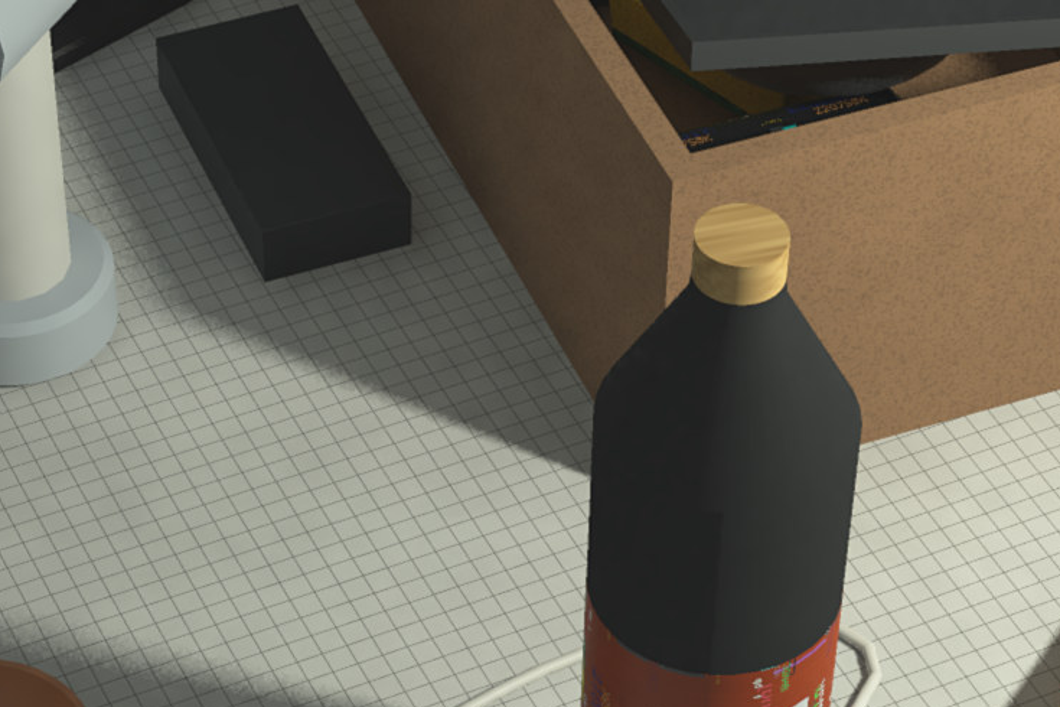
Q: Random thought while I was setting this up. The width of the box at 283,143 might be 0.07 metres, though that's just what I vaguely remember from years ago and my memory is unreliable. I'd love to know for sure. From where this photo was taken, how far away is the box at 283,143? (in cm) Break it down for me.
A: Physical span ≈ 7.4 cm
Opposite edges: (209, 181), (355, 102)
Span in the image = √((355 − 209)² + (181 − 102)²) = 166 px
Focal length ≈ 3710 px
Depth = focal length × physical span / span in the image = 3710 × 7.4 / 166 = 165.4 cm
